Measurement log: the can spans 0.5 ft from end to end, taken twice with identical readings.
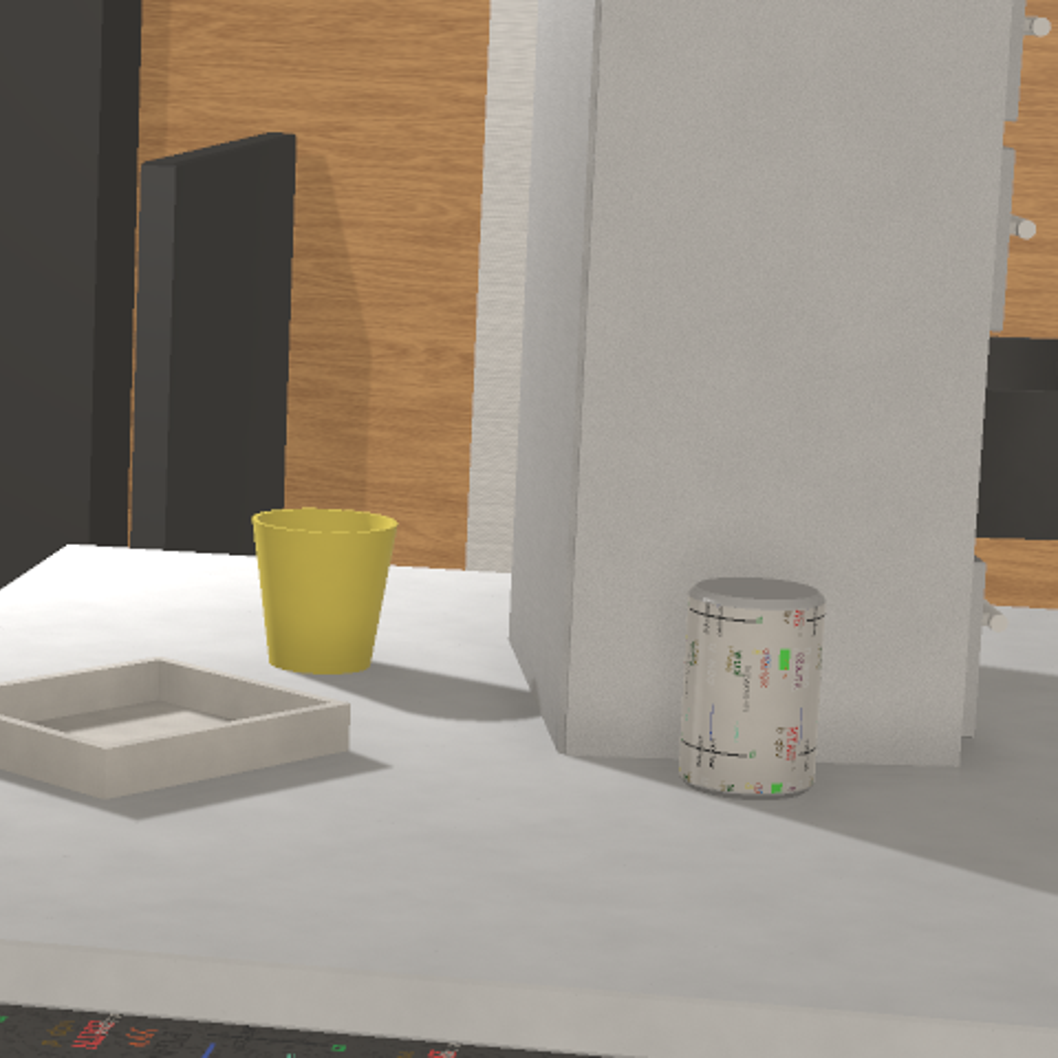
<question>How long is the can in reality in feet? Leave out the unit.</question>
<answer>0.5</answer>
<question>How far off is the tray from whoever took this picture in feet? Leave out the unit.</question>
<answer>8.1</answer>
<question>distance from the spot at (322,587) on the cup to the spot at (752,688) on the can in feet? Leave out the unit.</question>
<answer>1.5</answer>
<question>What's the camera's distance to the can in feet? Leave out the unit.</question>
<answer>7.5</answer>
